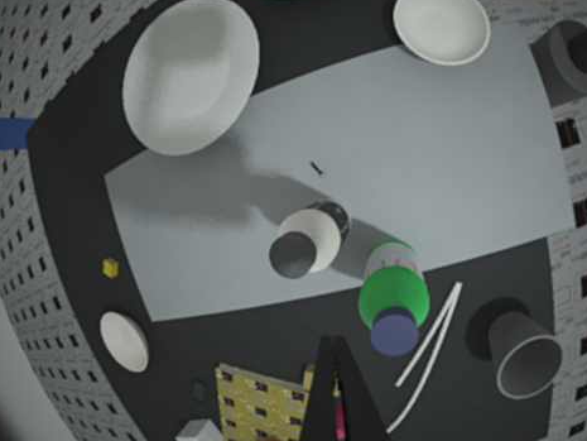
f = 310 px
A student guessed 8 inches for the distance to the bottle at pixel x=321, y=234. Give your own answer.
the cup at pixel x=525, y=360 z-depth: 10 inches
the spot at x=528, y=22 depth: 35 inches
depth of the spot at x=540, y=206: 10 inches
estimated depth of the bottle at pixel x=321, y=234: 9 inches
